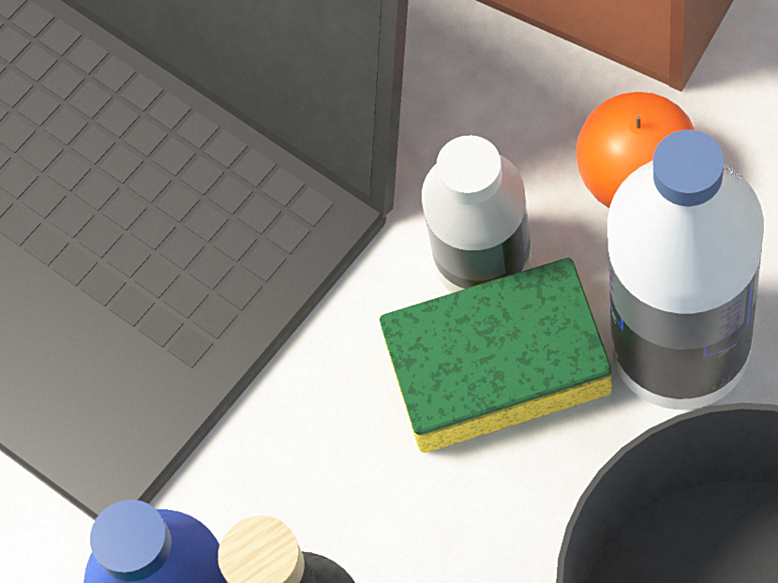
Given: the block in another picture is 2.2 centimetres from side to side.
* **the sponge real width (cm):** 7
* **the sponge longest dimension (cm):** 9.9
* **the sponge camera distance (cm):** 110.5
